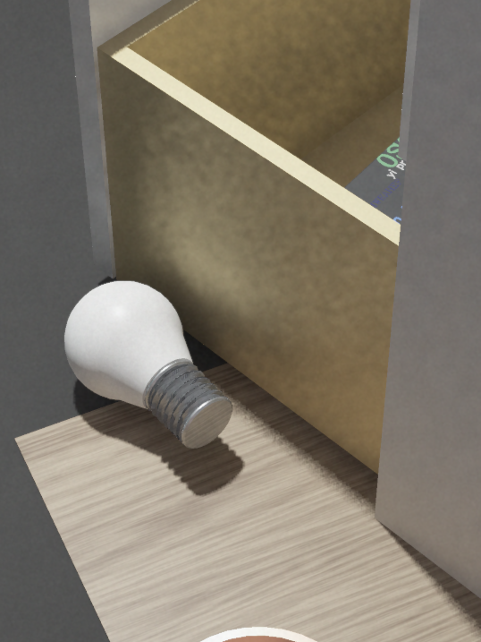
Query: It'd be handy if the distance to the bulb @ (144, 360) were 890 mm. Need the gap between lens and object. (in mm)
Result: 691 mm
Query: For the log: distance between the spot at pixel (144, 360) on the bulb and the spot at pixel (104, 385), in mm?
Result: 22 mm
